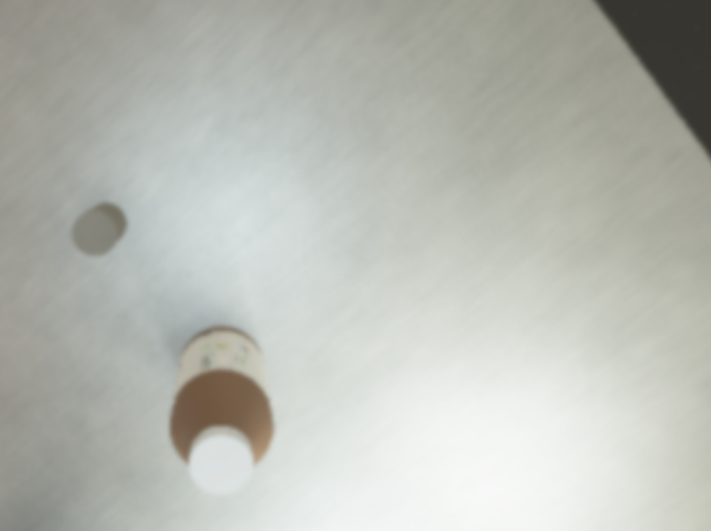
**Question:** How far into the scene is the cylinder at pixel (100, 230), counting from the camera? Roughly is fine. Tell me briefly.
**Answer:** I'd estimate 47 cm.

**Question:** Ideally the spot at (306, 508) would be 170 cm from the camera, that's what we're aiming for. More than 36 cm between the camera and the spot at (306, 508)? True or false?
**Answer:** True

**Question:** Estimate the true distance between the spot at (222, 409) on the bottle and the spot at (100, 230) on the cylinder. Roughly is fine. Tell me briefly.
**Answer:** approx 14 cm

